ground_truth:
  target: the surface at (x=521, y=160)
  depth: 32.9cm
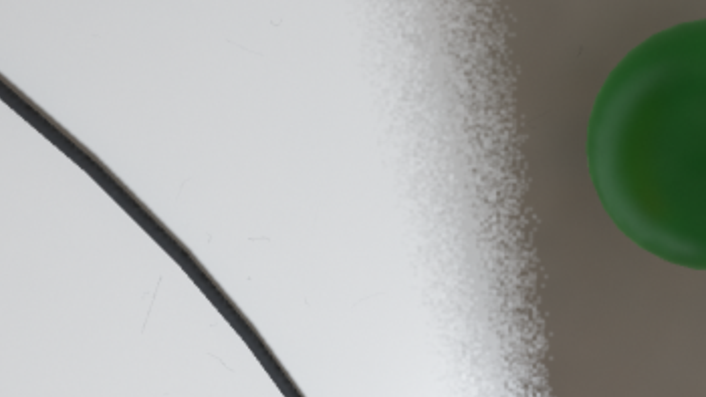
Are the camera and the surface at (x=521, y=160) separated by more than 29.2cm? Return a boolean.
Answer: True
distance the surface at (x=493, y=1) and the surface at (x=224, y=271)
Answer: 13.6cm.
